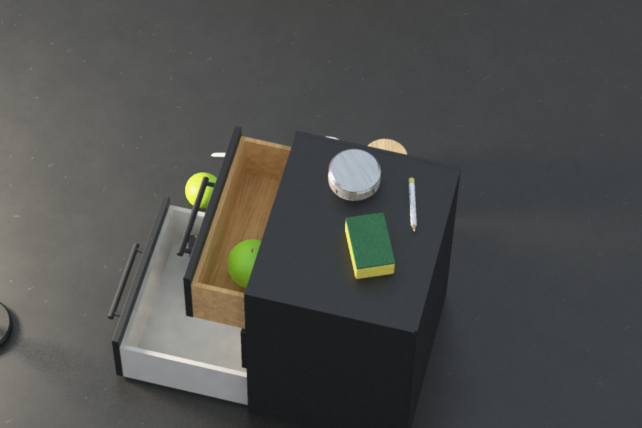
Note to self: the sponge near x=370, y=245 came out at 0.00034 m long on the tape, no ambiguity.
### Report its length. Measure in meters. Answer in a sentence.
Roughly 0.1 m. The 0.00034 m figure must have the wrong number or unit.

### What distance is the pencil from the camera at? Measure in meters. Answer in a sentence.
The pencil sits about 3.61 m away.

